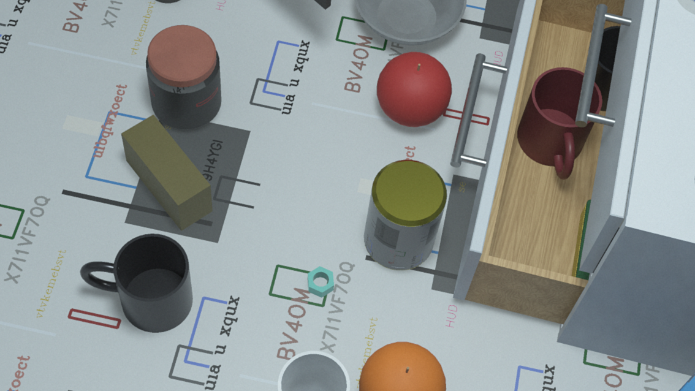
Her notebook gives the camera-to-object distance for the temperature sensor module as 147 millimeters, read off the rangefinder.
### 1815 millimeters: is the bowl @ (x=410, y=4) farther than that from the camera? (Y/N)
N.

